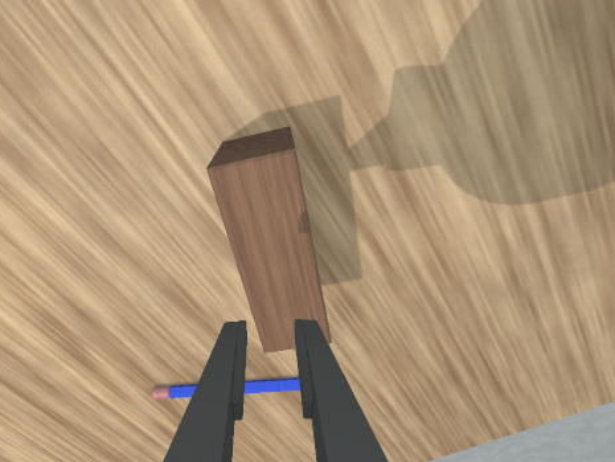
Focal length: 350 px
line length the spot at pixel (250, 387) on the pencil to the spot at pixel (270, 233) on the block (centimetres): 15.8
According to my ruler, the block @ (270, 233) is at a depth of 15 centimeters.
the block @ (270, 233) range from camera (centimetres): 15
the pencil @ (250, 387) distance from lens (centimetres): 25.5
